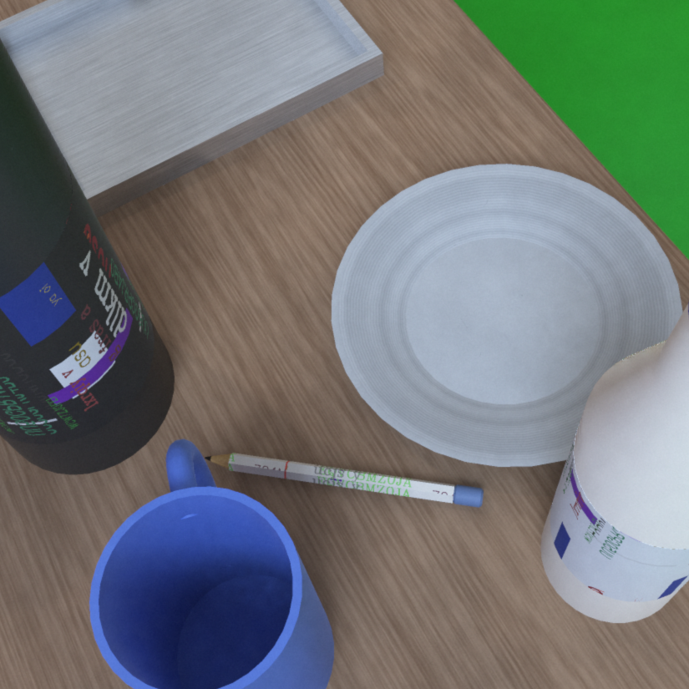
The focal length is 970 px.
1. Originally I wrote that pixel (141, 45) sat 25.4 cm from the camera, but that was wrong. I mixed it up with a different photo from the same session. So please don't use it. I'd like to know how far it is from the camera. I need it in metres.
~0.582 metres
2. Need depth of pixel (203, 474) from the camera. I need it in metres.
~0.398 metres
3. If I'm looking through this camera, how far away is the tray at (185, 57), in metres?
~0.575 metres
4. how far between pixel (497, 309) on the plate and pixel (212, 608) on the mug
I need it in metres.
~0.195 metres
